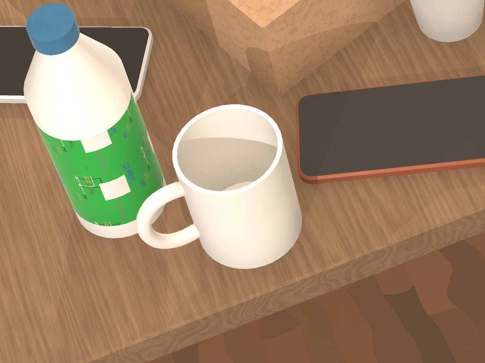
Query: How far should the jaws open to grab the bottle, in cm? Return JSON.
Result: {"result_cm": 6.4}
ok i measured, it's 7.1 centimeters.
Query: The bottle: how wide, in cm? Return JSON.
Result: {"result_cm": 7.1}
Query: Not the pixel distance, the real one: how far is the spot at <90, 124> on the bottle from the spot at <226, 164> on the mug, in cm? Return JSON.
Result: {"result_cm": 13.5}
